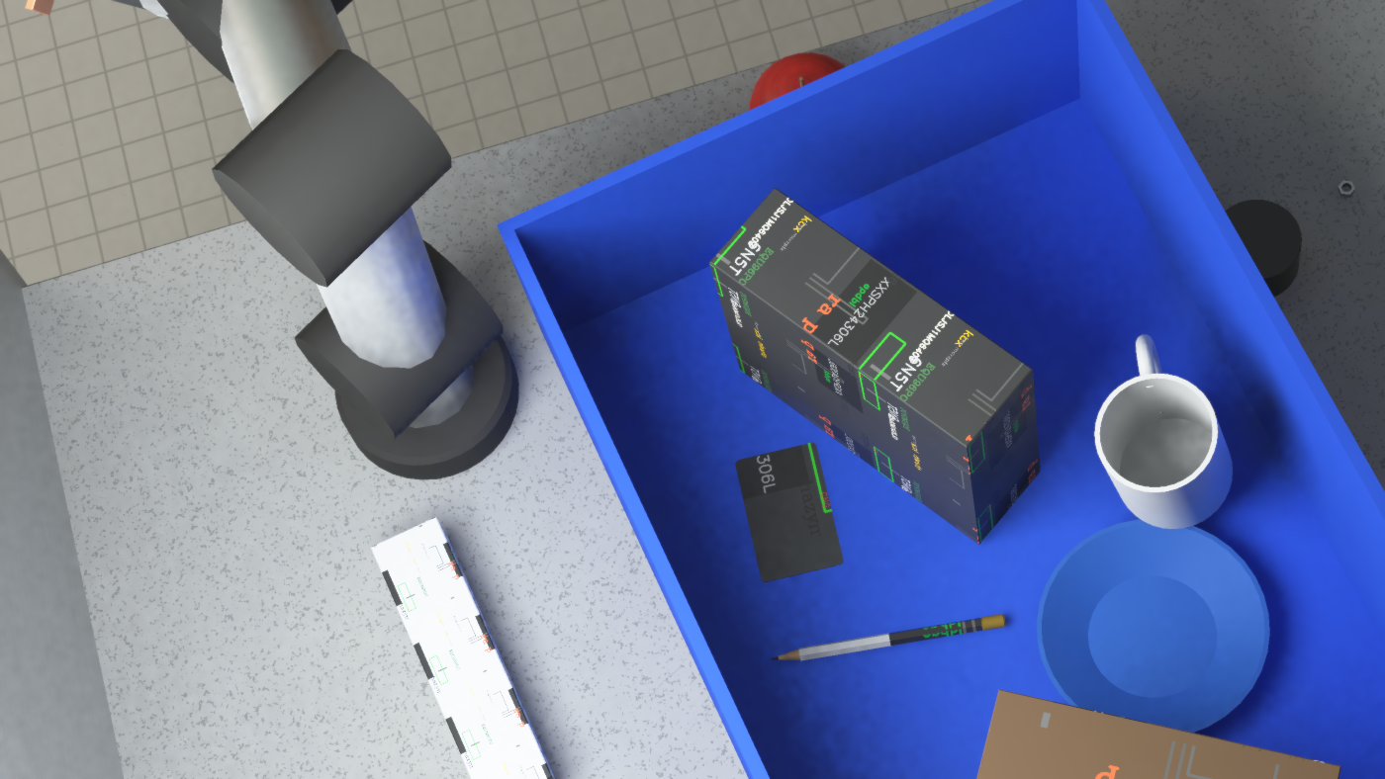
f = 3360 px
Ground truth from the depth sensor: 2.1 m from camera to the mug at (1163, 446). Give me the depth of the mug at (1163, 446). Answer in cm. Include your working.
Distance = 210.0 cm (your figure)
There's nothing to calculate: the depth is 210.0 cm.
